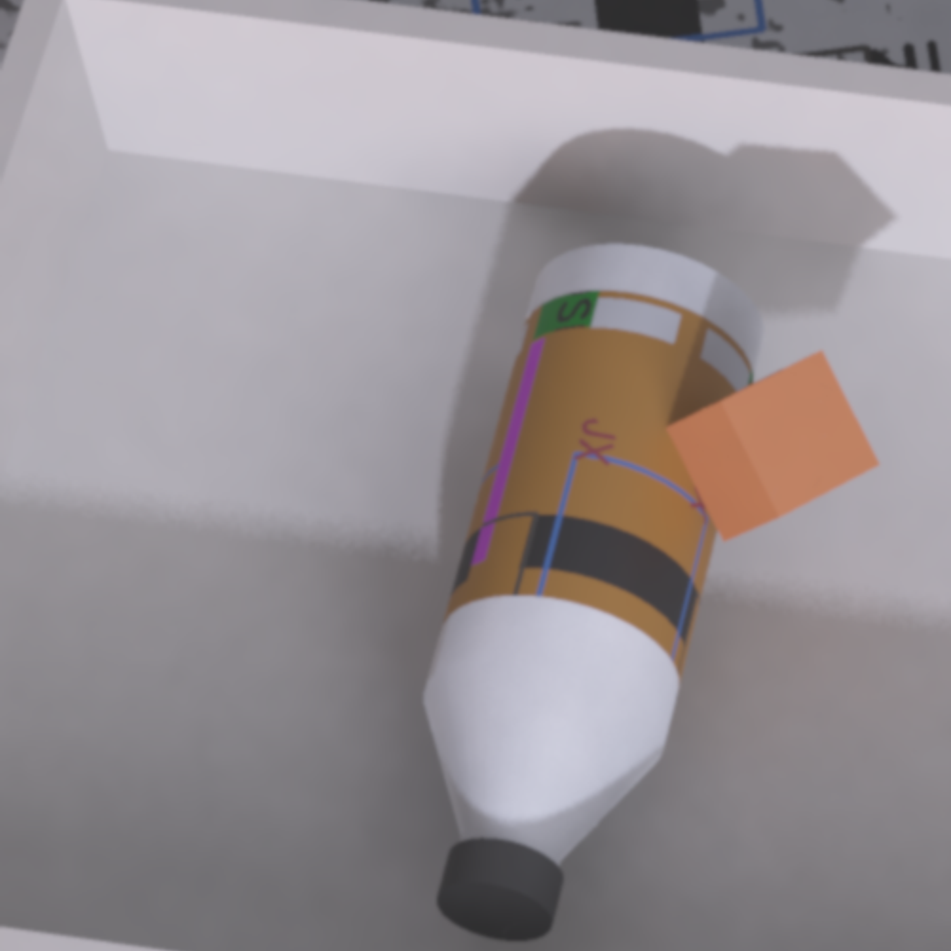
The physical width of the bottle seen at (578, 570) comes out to 0.2 ft.
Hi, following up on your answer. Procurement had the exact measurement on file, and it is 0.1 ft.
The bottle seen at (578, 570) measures 0.1 ft across.
